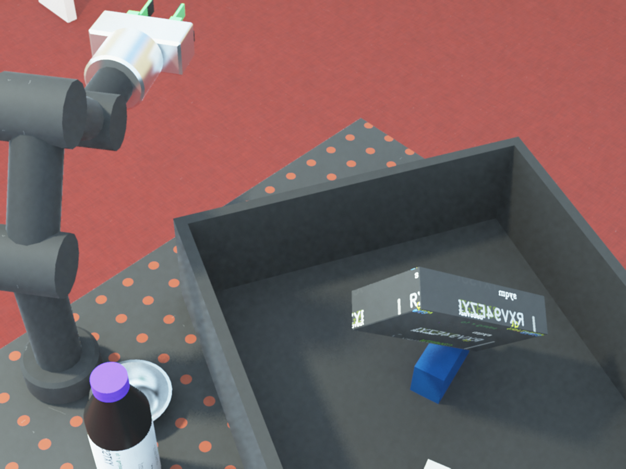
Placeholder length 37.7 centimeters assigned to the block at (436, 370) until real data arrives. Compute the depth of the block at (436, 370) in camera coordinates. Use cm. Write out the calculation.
Actual span: about 5.7 cm
Opposite edges: (420, 395), (449, 346)
Span in the image = sqrt((449 - 420)^2 + (395 - 346)^2) = 57 px
Focal length: about 900 px
Distance = focal length * actual span / span in the image = 900 * 5.7 / 57 = 90.0 cm
